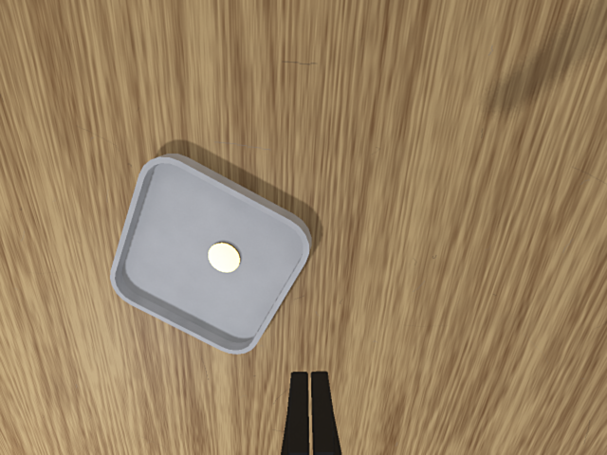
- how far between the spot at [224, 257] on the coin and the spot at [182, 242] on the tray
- 0.034 m
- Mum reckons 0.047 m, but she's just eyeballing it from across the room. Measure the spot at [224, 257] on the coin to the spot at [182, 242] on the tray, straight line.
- 0.034 m
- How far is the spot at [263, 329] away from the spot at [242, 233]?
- 0.079 m
